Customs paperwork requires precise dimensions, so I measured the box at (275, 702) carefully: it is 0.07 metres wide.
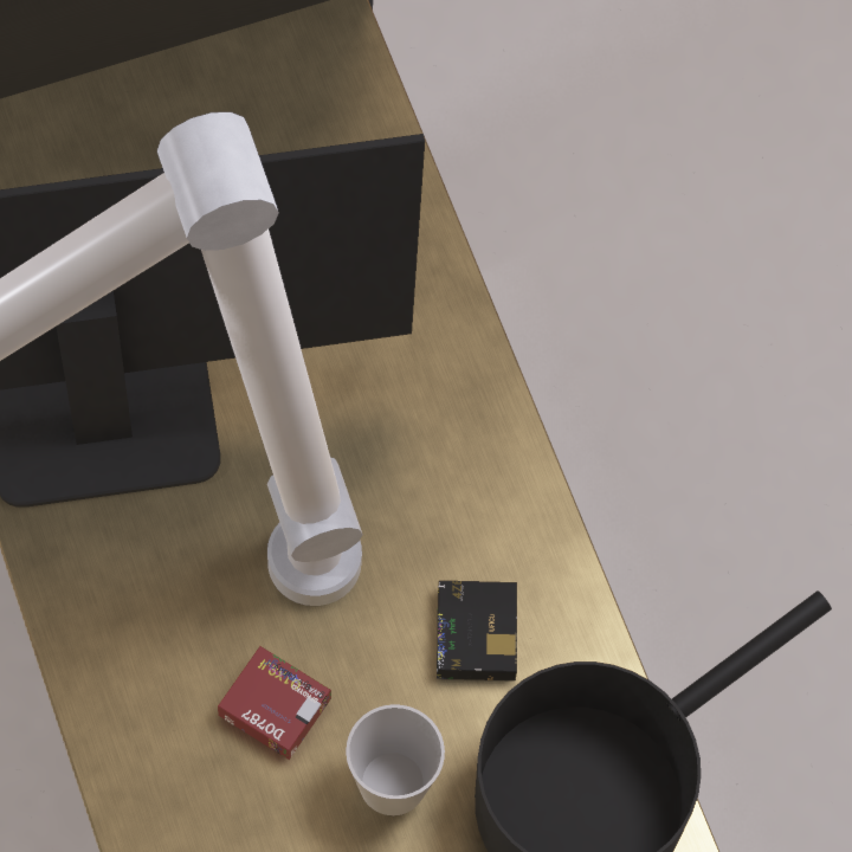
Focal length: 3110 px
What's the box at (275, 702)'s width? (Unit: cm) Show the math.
Actual size = 7.0 cm (from the question)
So the width is 7.0 cm.
